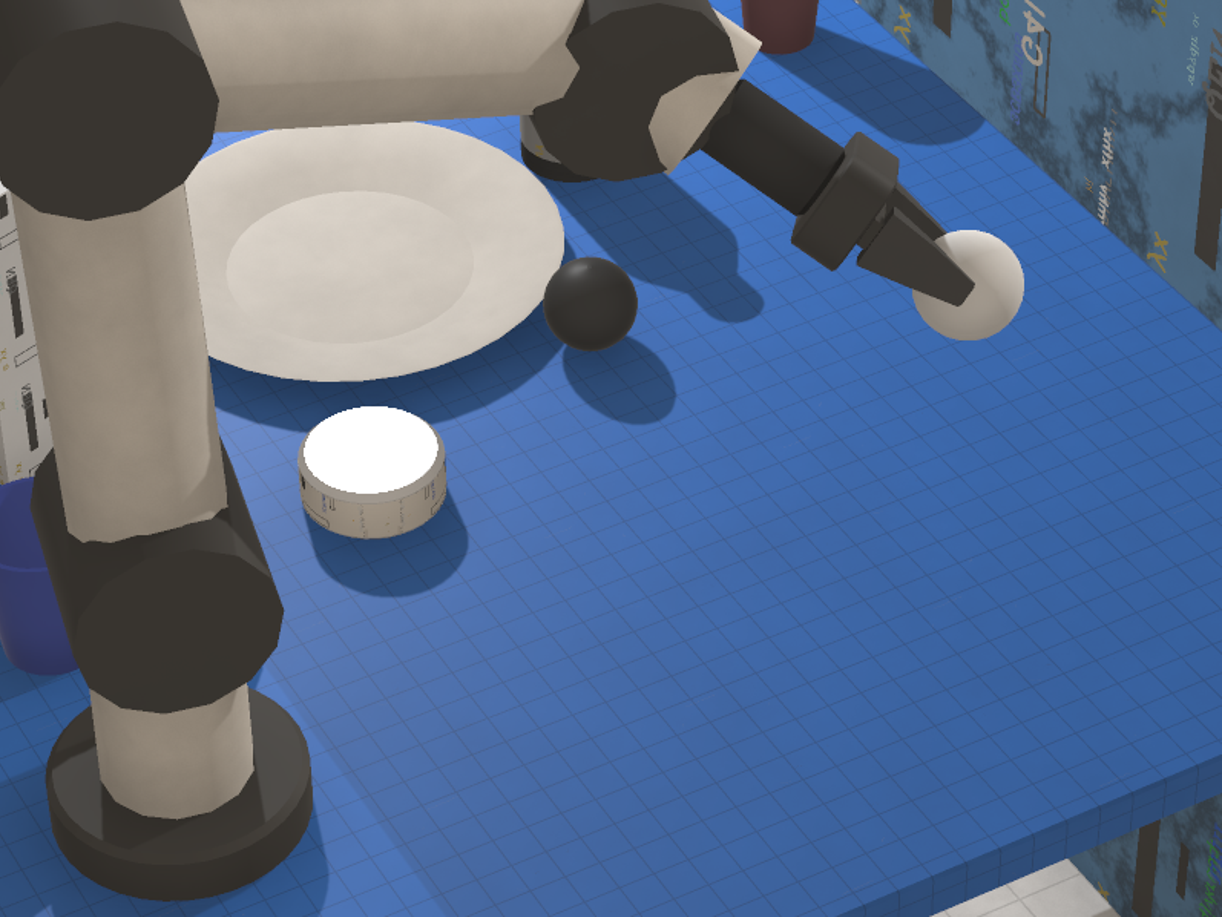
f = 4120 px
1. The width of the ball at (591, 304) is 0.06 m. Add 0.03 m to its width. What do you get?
It works out to 0.09 m.
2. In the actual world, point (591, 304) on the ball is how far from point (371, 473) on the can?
I get 0.2 m.
